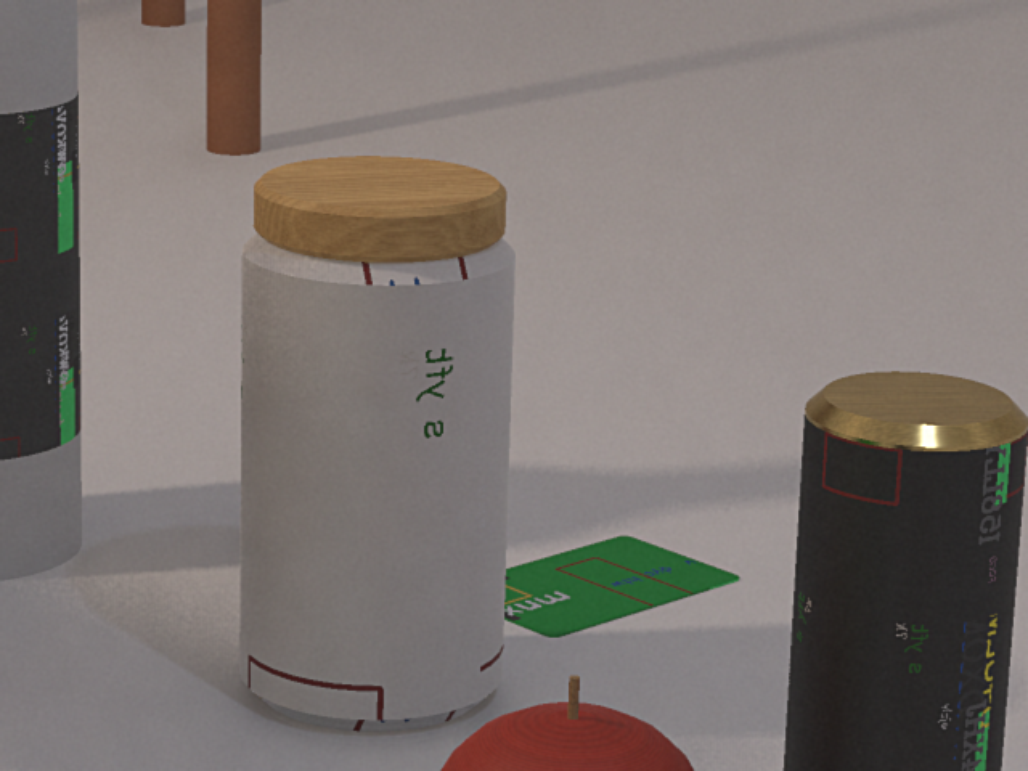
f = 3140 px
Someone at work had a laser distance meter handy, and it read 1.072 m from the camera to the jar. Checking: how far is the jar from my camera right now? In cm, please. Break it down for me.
Depth = 107.2 cm (given)
There's nothing to calculate: the depth is 107.2 cm.
